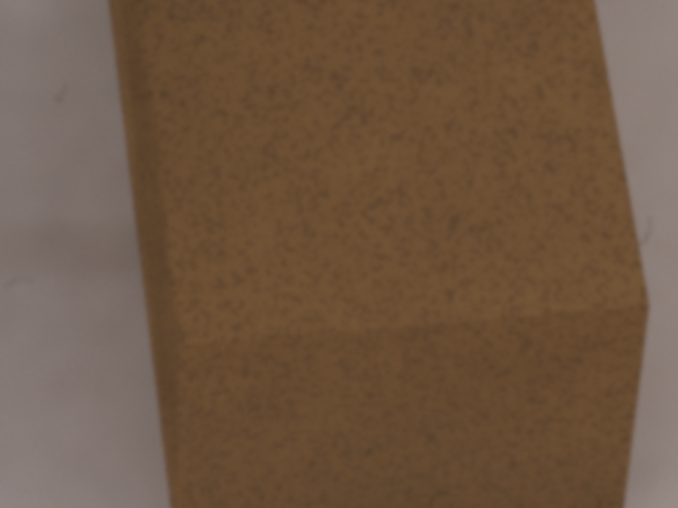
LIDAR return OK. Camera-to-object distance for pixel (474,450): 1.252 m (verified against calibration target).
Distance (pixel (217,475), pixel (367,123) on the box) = 0.079 m.
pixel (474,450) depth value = 1.252 m.
